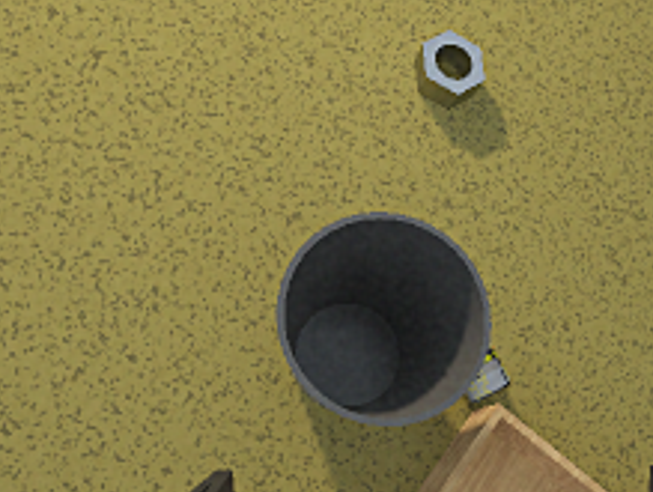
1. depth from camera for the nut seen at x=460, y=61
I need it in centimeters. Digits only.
44.2
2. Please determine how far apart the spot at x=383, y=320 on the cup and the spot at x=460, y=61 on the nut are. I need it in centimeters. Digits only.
18
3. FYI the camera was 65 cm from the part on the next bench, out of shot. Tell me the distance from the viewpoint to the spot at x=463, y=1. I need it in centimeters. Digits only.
46.8
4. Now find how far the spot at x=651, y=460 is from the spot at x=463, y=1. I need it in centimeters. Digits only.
32.9
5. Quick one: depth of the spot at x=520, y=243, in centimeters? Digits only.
41.9
